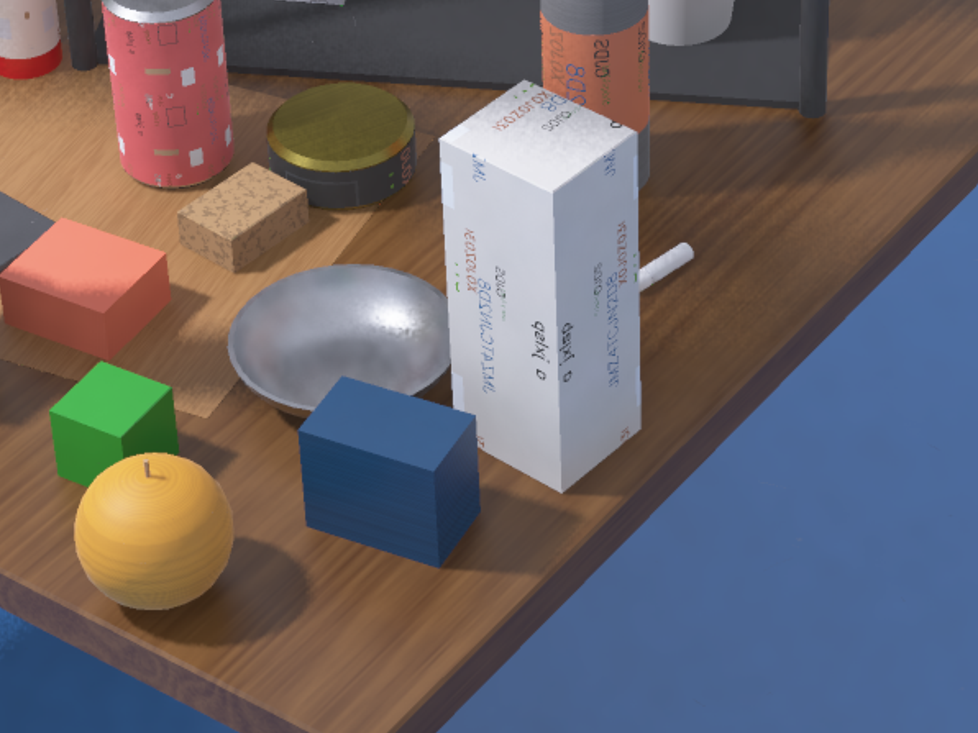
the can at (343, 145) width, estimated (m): 0.08
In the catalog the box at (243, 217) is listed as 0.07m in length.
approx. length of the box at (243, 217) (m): 0.07
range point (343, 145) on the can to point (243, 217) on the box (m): 0.08
